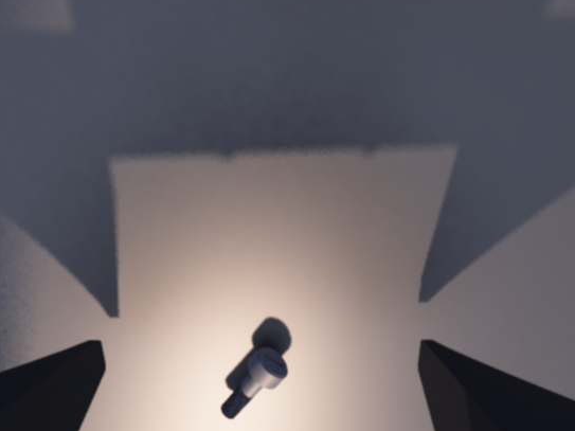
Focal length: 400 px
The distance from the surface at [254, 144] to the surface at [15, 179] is 6.2 centimeters.
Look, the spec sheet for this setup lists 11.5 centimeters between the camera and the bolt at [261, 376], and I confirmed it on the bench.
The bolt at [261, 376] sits 11.5 centimeters from the camera.
